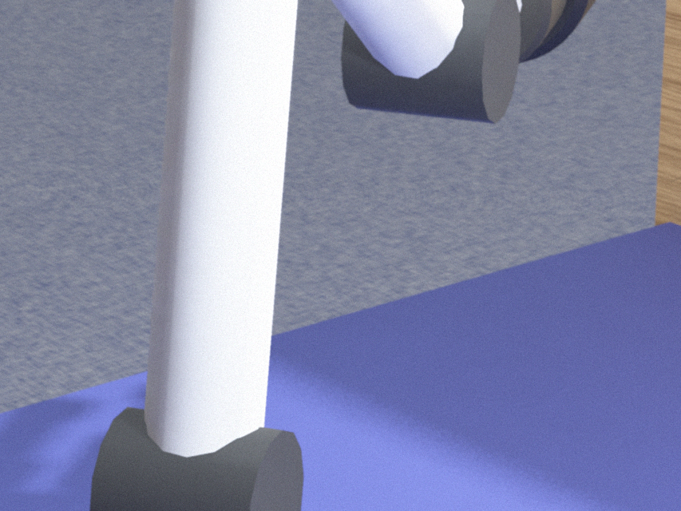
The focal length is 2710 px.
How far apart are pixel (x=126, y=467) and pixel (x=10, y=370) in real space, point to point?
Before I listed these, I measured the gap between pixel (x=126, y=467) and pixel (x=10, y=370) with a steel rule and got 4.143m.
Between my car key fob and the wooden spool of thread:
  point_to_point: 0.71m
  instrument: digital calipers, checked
4.143m
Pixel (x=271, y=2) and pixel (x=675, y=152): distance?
Approximately 1.044m
